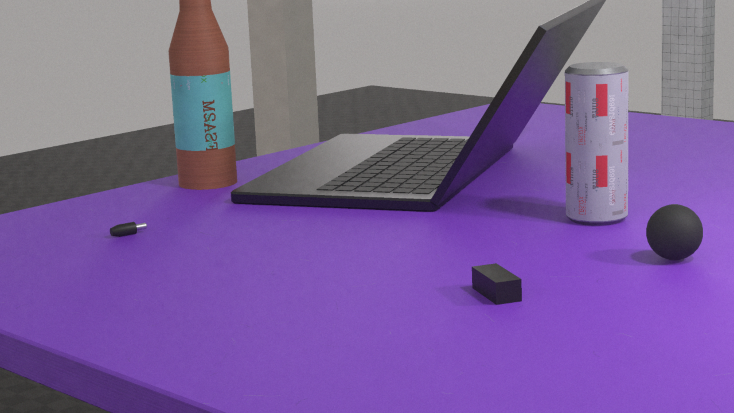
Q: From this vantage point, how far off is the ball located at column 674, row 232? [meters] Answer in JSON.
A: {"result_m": 0.999}
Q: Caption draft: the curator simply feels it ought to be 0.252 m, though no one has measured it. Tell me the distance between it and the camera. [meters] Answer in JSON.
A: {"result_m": 0.999}
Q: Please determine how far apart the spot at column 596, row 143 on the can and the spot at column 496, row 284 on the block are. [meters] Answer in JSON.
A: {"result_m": 0.235}
